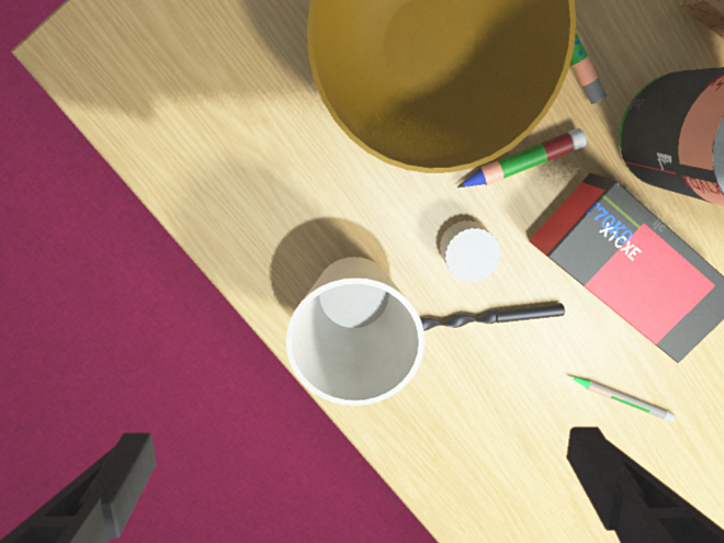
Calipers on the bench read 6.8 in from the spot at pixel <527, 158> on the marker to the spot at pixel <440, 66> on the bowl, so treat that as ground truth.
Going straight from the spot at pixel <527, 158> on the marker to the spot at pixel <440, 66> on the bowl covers 6.8 in.
